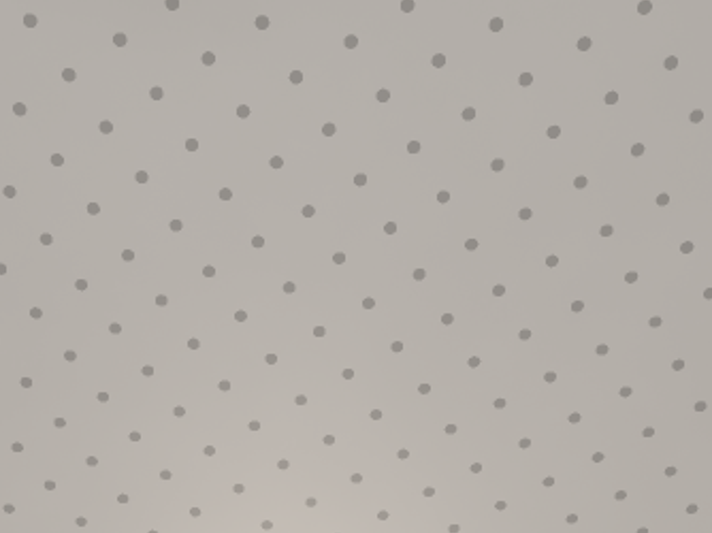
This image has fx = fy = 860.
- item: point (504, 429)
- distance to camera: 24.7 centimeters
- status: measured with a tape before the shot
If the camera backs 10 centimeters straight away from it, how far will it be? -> 34.7 centimeters
